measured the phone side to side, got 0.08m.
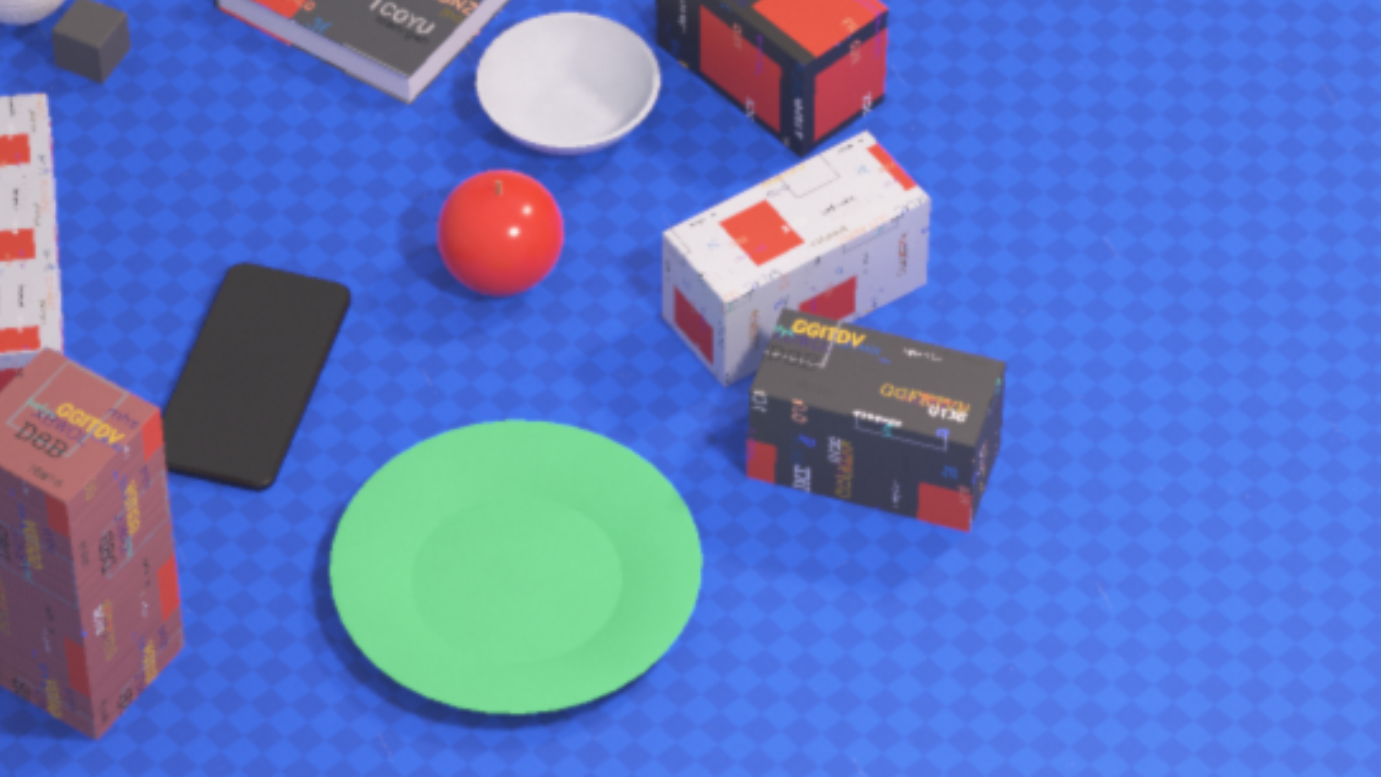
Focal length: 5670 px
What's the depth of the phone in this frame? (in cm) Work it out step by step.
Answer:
Real span = 8.0 cm (your figure)
Opposite edges: (192, 350), (309, 400)
Apparent span = √((309 − 192)² + (400 − 350)²) = 127 px
Distance from the camera = focal length × real span ÷ apparent span = 5670 × 8.0 ÷ 127 = 357.2 cm
